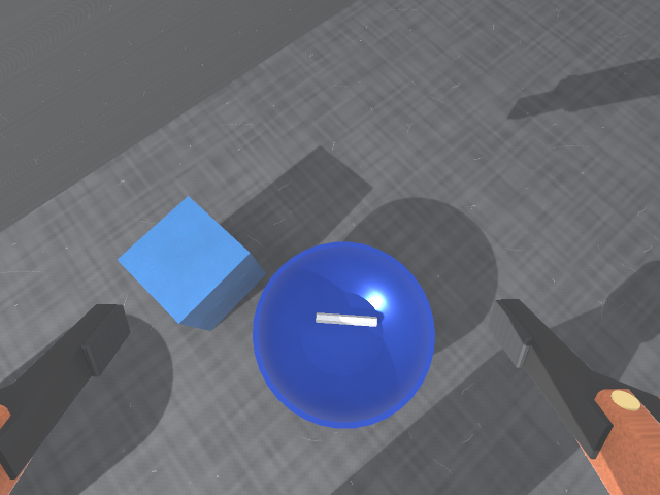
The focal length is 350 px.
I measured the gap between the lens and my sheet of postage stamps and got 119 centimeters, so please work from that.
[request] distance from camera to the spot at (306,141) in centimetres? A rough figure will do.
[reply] Close to 27 centimeters.
